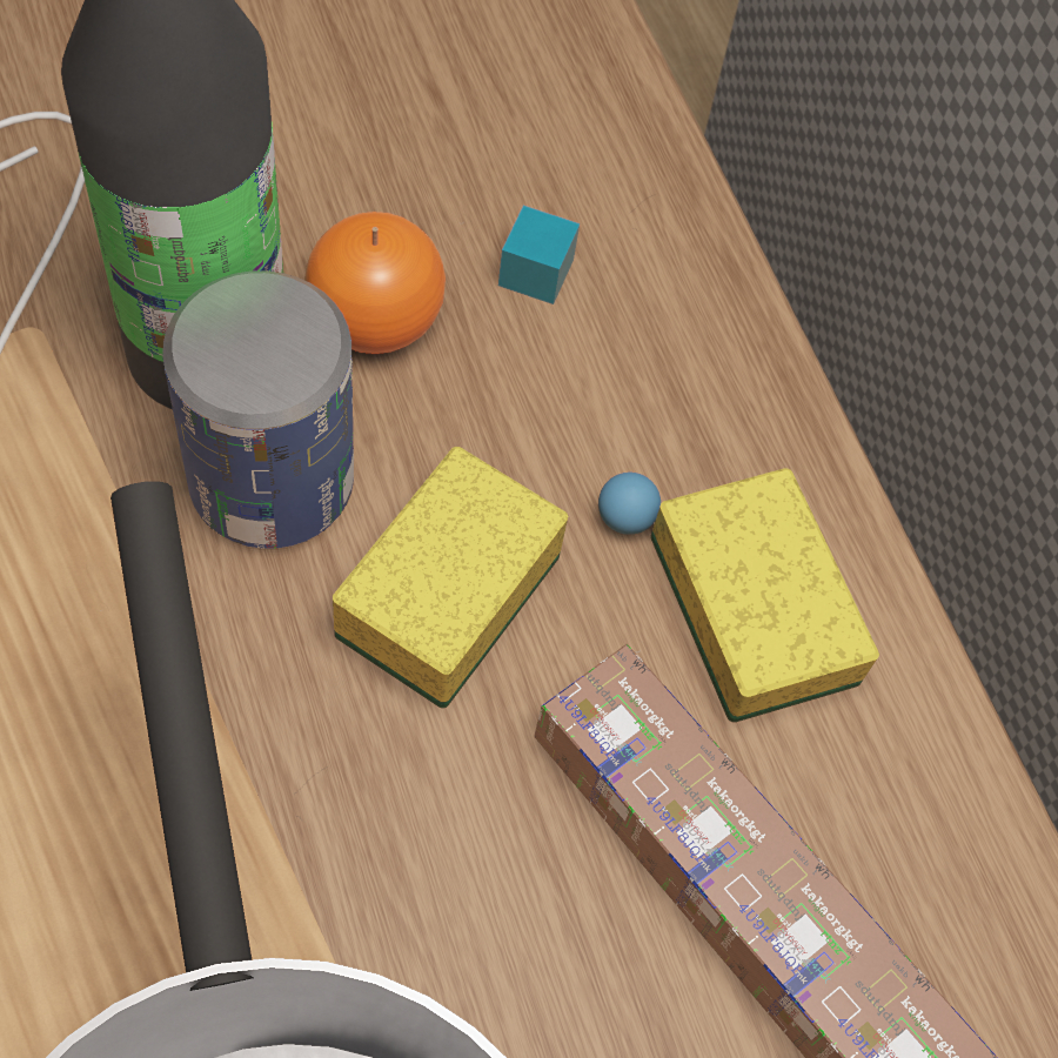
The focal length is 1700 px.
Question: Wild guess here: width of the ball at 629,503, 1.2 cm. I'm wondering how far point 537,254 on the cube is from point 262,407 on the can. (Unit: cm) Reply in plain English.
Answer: The direct distance between point 262,407 on the can and point 537,254 on the cube works out to 19.6 cm.

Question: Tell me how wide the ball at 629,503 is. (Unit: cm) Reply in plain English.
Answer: The width across the ball at 629,503 works out to 2.6 cm.

